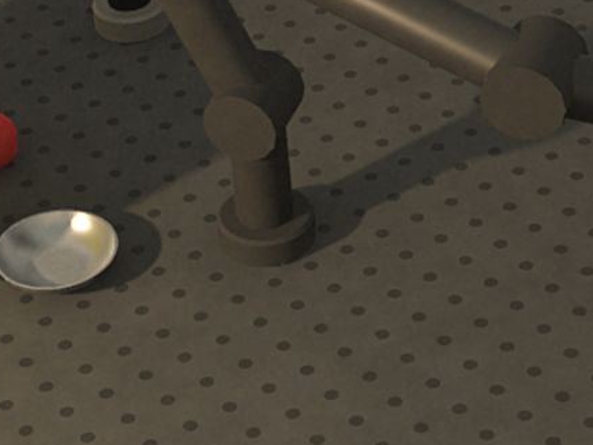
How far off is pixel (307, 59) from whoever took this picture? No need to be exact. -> 8ft
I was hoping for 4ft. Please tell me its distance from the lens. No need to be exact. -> 8ft
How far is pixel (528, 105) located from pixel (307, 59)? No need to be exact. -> 2ft
